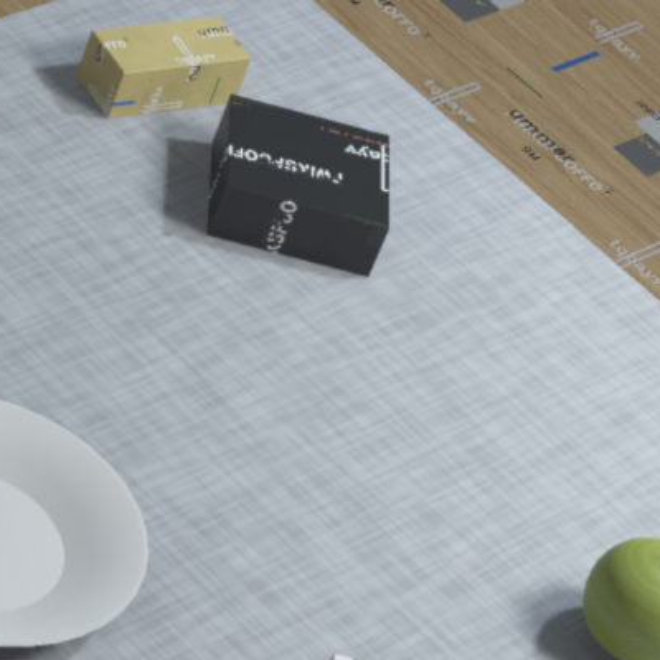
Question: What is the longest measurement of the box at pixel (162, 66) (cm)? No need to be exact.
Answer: 10cm or so.

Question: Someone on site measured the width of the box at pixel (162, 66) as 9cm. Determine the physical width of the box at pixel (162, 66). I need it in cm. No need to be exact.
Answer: From what you told me, 9cm.

